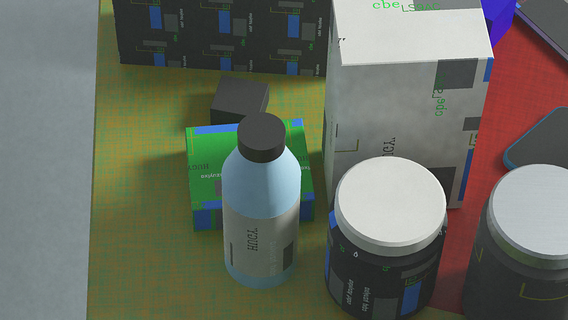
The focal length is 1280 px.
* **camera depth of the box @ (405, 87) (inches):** 32
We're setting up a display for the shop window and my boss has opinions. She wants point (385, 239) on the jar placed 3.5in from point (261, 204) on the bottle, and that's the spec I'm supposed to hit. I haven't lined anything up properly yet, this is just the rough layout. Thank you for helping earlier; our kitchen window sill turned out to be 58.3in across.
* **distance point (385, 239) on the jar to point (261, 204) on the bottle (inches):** 3.2
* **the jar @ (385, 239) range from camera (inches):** 31.2
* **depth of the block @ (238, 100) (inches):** 37.8
